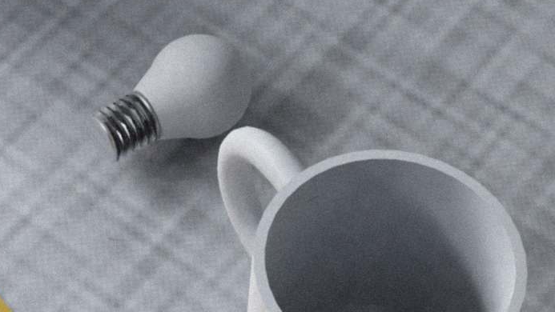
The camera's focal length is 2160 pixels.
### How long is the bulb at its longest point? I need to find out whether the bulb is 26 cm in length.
Somewhere around 5.1 cm.

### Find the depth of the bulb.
65.5 cm.

